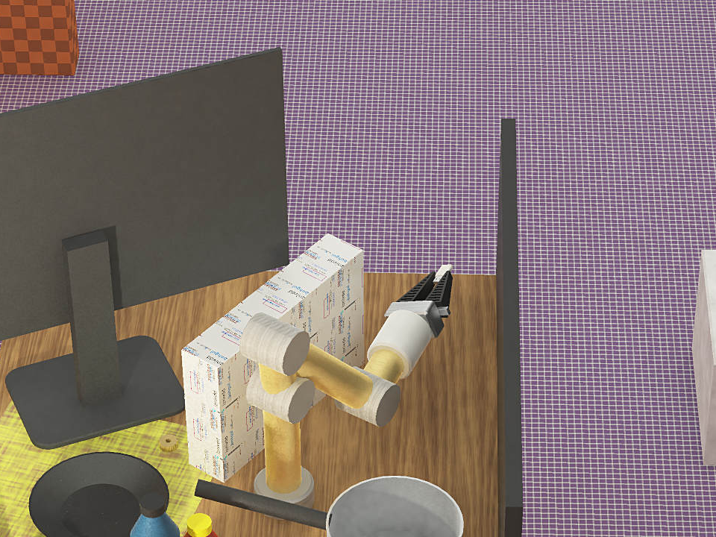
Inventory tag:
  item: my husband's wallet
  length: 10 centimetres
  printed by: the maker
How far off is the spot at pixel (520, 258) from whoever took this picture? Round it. 502 centimetres
